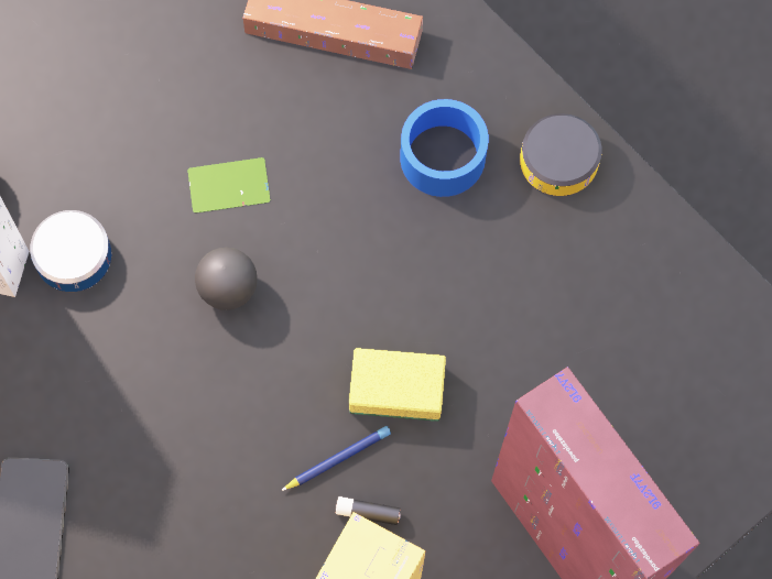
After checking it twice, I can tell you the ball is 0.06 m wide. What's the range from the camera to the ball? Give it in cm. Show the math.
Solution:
Physical span ≈ 6.0 cm (given)
Opposite edges: (195, 279), (257, 279)
Apparent span = 257 - 195 = 62 px
Focal length ≈ 1690 px
Distance from the camera = focal length * physical span / apparent span = 1690 * 6.0 / 62 = 163.5 cm
